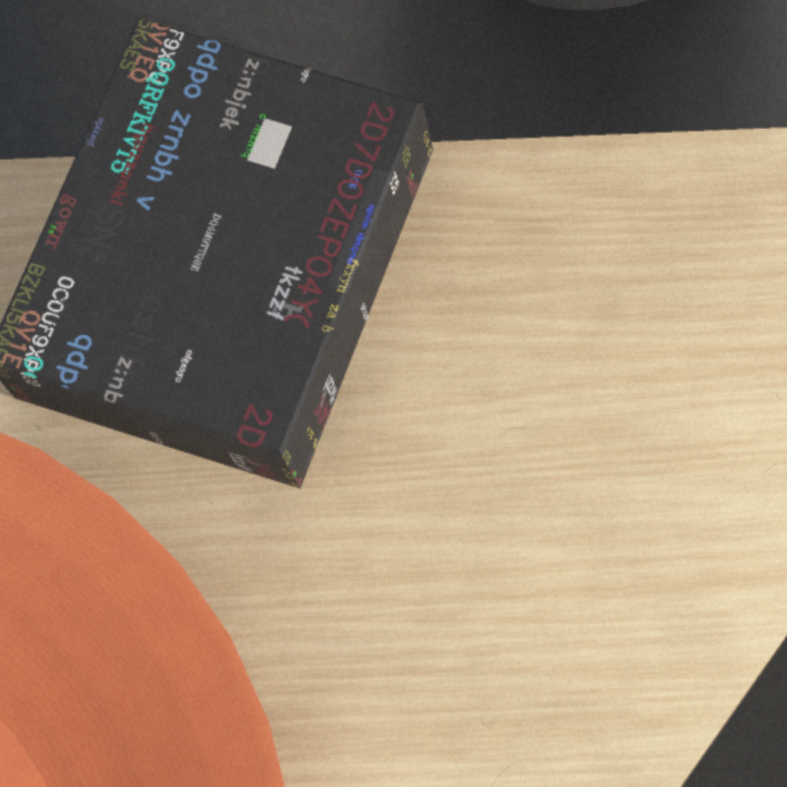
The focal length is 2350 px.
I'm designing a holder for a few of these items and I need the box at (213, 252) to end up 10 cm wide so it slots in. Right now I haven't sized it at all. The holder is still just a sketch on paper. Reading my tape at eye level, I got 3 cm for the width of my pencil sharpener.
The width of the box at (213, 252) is 7 cm.
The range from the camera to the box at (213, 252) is 50 cm.
